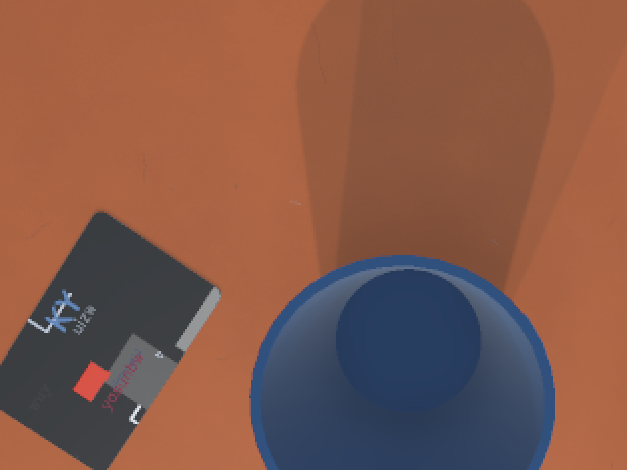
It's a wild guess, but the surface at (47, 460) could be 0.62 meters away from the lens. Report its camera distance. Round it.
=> around 0.36 meters
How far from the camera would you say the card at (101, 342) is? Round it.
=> around 0.35 meters
